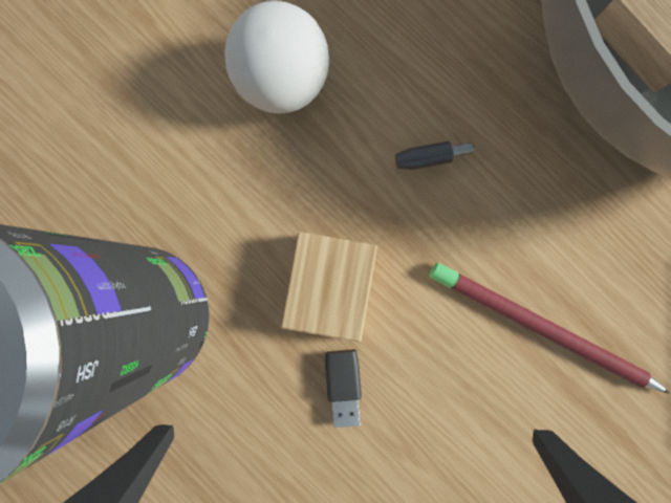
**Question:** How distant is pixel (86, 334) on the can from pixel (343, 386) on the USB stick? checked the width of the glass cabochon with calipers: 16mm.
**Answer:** 121mm.

